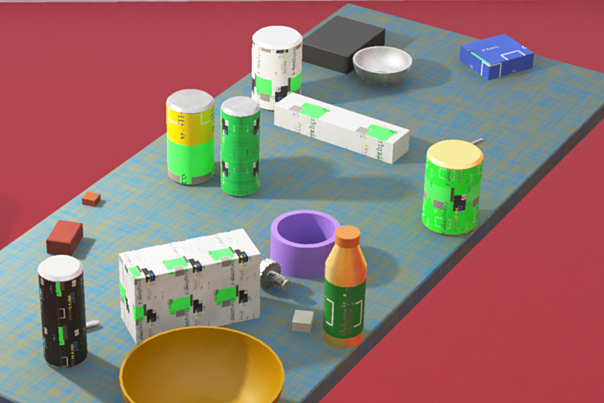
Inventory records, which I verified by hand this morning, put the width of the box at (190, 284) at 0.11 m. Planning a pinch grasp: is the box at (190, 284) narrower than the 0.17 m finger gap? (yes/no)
Yes.
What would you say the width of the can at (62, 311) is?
Roughly 0.05 m.
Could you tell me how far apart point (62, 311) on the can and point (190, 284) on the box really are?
Roughly 0.17 m.
